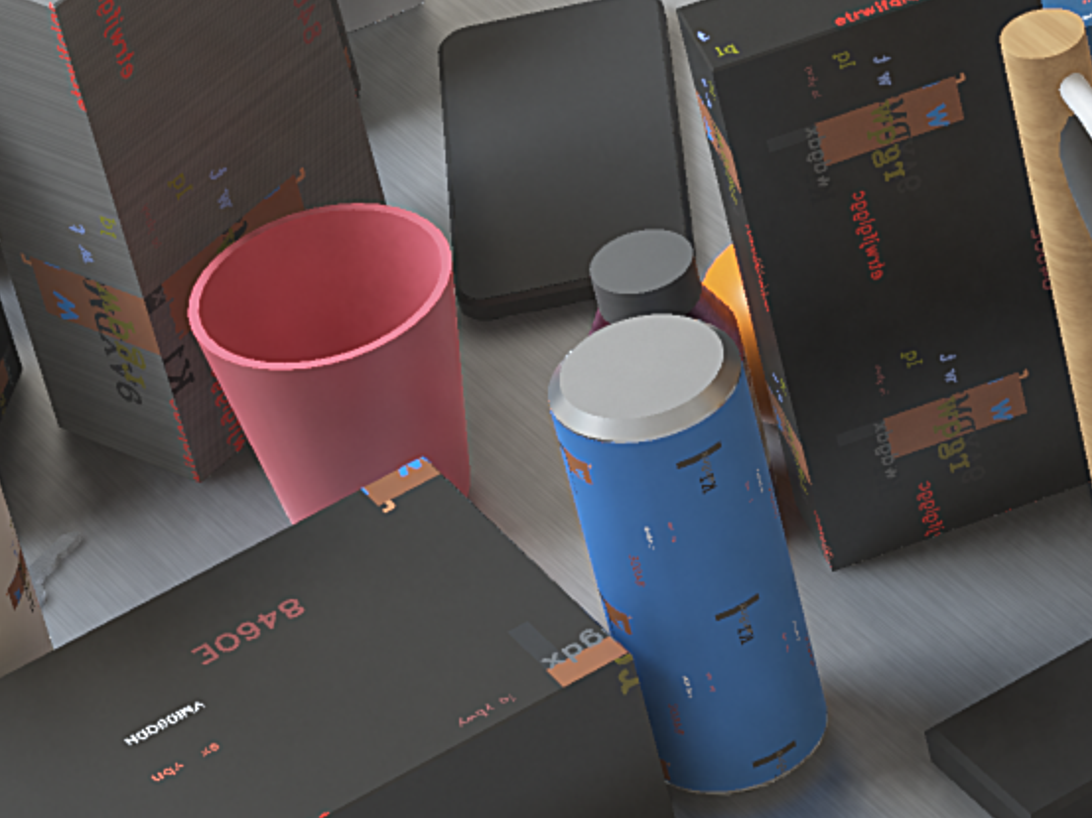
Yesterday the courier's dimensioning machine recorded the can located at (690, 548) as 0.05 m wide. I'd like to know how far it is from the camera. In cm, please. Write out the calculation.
Physical size ≈ 5.0 cm (given)
Edge pixels: (596, 578), (784, 531)
Size in pixels = √((784 - 596)² + (578 - 531)²) = 194 px
Focal length ≈ 6650 px
Depth = focal length × physical size / size in pixels = 6650 × 5.0 / 194 = 171.4 cm
